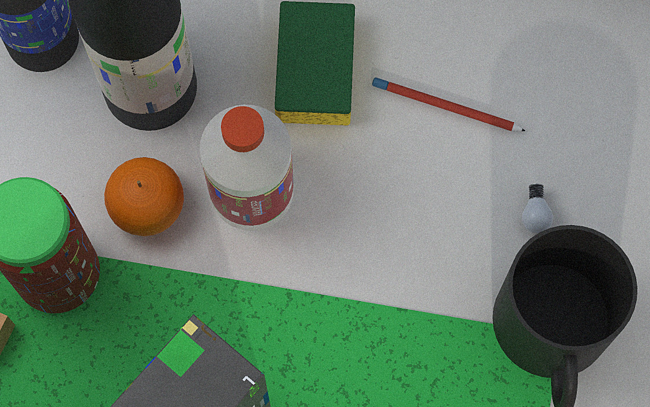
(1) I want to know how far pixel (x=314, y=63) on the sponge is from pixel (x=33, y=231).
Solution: 11.2 inches
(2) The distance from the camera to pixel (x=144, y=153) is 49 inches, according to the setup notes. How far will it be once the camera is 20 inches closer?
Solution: 29 inches
